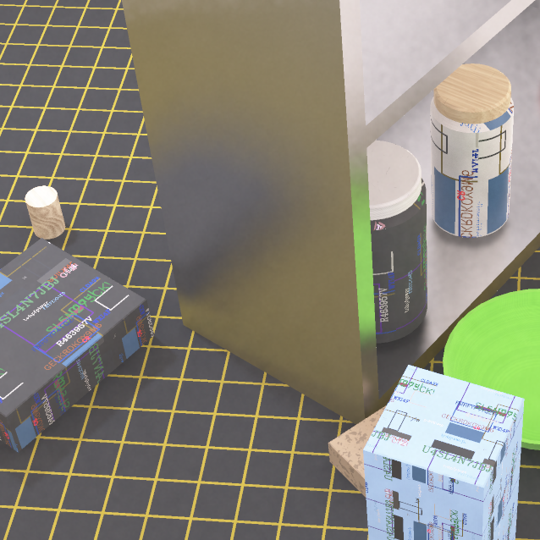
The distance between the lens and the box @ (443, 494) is 82.5 cm.
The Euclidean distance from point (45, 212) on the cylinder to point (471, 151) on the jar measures 36.7 cm.
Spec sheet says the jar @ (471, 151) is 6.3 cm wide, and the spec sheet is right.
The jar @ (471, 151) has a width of 6.3 cm.
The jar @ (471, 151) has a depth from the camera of 112.2 cm.
